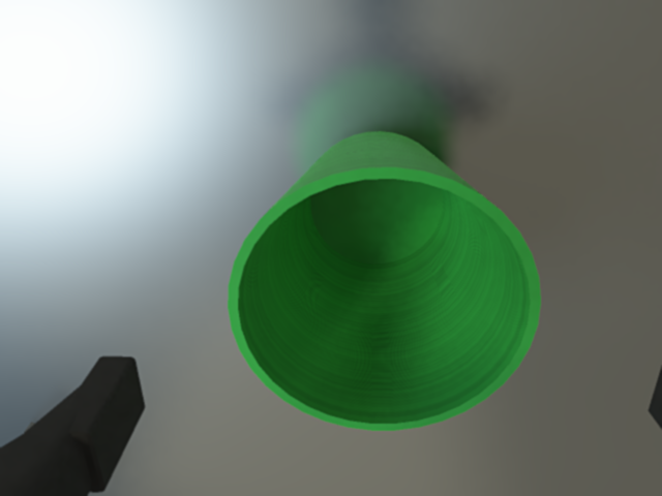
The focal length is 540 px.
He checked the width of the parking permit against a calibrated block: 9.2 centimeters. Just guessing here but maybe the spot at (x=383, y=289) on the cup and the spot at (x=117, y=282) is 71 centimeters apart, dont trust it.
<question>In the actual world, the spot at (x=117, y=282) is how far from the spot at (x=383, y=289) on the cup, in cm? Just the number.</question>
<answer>13.1</answer>
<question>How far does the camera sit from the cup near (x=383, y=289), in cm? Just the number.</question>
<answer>22.9</answer>
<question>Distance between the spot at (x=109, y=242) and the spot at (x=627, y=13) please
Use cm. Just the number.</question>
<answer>23.5</answer>
